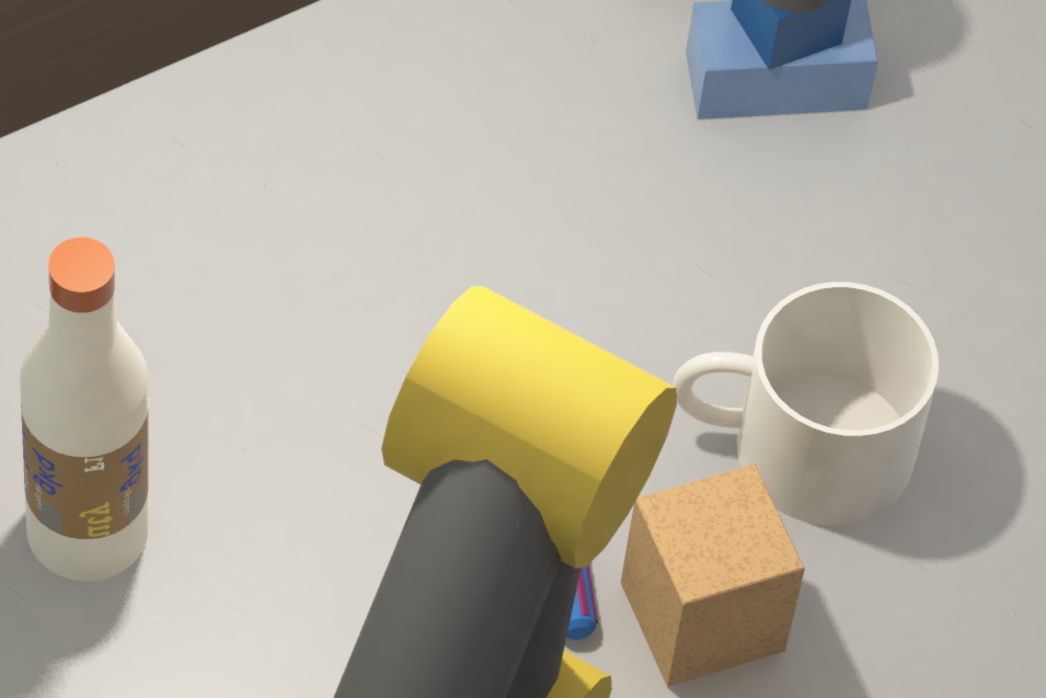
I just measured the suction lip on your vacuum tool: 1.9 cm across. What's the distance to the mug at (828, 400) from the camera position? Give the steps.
Physical span ≈ 10.8 cm
Edges: (756, 464), (915, 313)
Apparent span = √((915 − 756)² + (464 − 313)²) = 219 px
Focal length ≈ 4580 px
Distance = focal length × physical span / apparent span = 4580 × 10.8 / 219 = 225.9 cm
